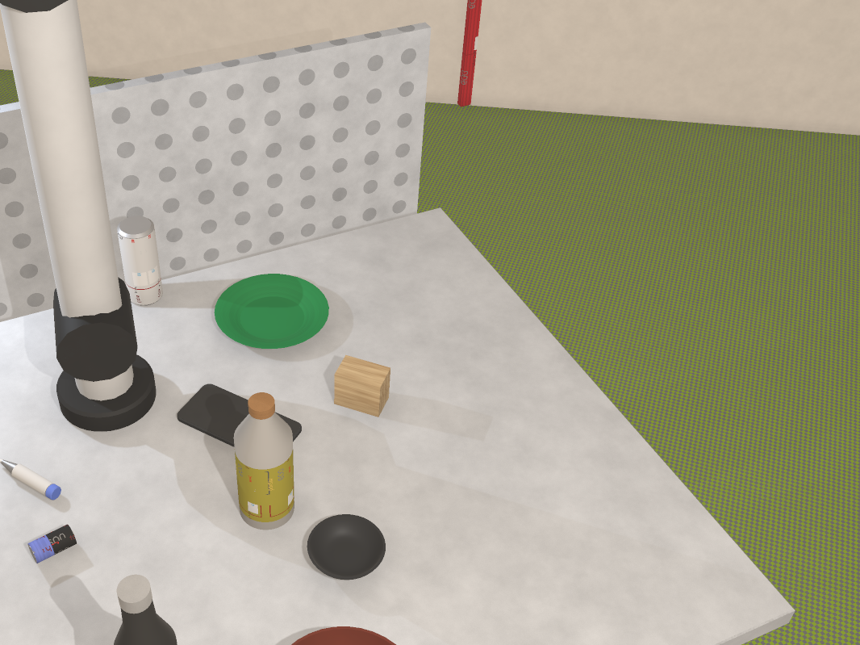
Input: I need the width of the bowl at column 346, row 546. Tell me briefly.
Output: roughly 0.09 m
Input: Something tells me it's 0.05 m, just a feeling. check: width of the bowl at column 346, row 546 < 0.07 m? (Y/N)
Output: N
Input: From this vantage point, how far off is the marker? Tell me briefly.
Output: Close to 1.31 m.
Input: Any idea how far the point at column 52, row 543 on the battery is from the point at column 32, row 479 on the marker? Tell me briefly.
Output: Just about 0.11 m.
